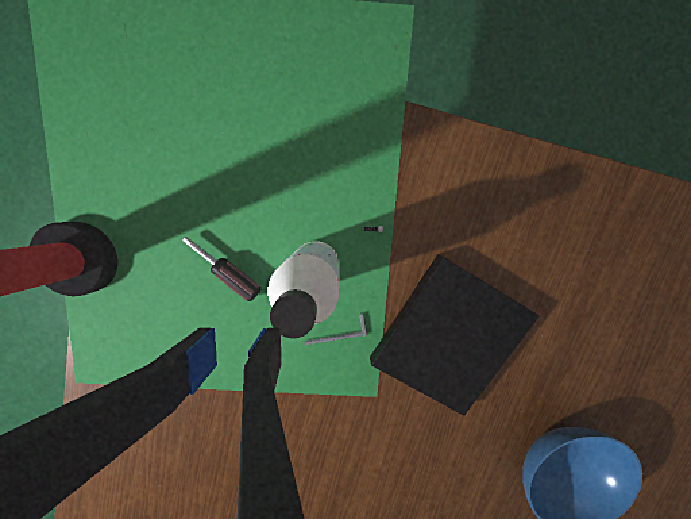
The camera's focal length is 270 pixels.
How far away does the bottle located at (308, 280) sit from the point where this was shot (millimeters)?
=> 206 millimeters
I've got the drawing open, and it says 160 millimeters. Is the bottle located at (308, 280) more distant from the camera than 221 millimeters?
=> no
